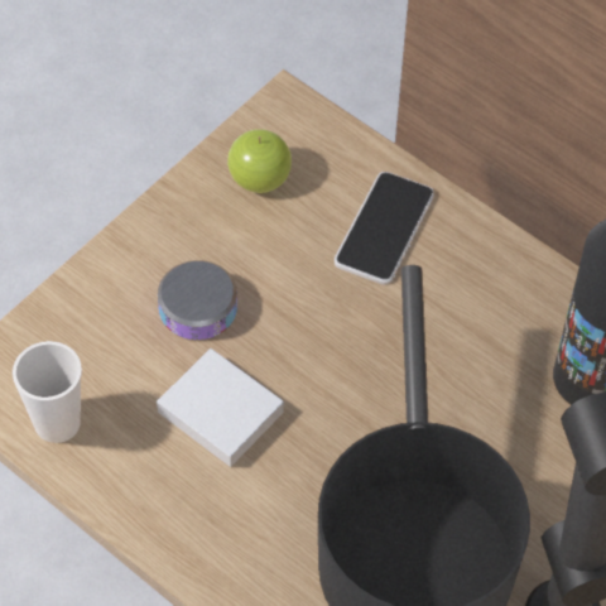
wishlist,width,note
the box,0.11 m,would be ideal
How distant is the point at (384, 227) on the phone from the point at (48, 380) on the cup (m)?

0.42

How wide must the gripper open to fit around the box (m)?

0.1

